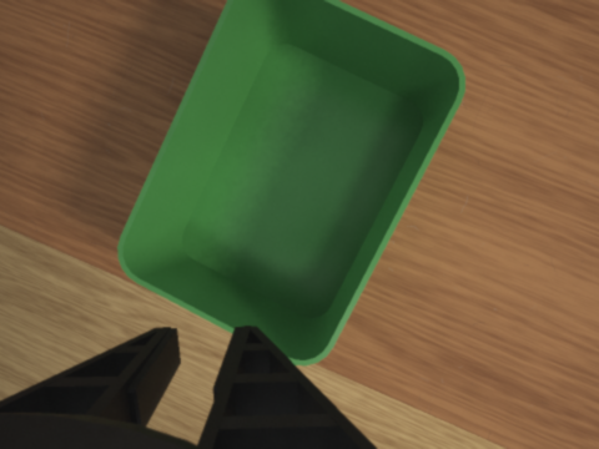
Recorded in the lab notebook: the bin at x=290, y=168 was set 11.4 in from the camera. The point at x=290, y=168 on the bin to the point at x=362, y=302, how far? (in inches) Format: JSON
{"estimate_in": 5.5}
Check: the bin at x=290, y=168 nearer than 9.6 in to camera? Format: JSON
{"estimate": false}
